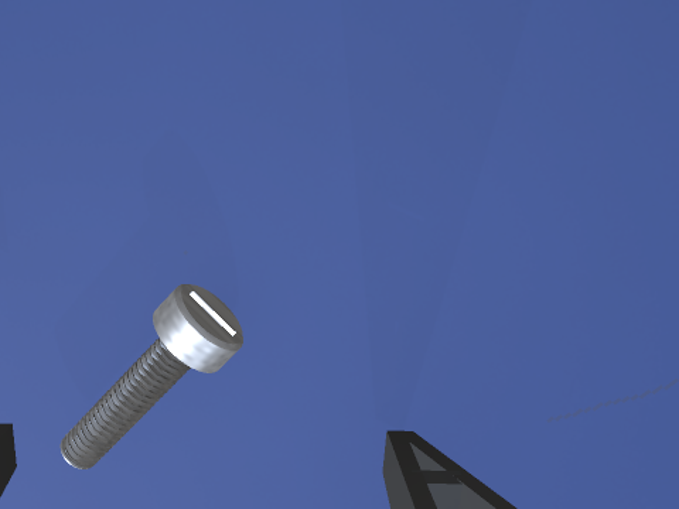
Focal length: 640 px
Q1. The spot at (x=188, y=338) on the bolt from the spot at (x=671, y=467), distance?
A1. 85 millimetres

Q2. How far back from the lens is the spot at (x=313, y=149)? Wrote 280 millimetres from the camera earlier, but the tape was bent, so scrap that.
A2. 108 millimetres

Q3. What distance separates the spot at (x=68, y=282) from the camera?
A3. 118 millimetres

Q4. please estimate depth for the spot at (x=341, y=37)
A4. 104 millimetres

